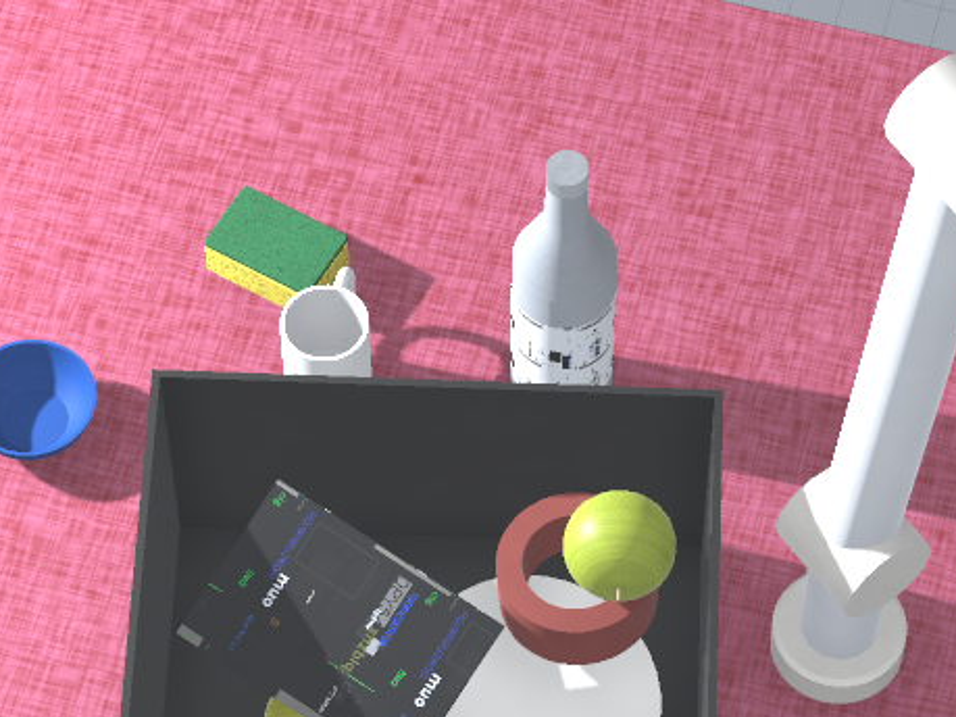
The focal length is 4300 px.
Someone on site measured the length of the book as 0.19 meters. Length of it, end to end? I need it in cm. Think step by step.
Physical size ≈ 19.0 cm (your figure)
There's nothing to calculate: the length is 19.0 cm.
